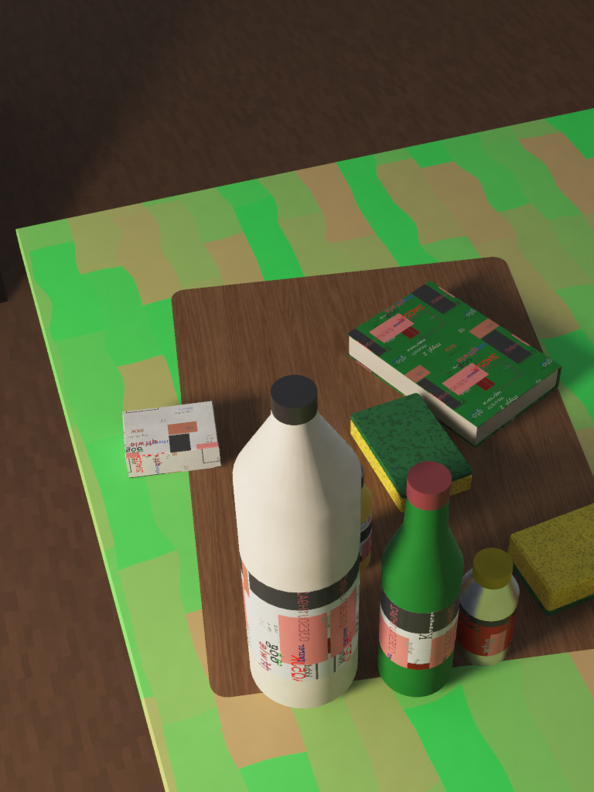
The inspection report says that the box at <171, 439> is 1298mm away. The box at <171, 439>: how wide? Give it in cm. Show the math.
Distance ≈ 129.8 cm (your figure)
Edges: (124, 445), (216, 433)
Apparent size = √((216 - 124)² + (445 - 433)²) = 93 px
Focal length ≈ 1240 px
True size = distance · apparent size / focal length = 129.8 · 93 / 1240 = 9.7 cm
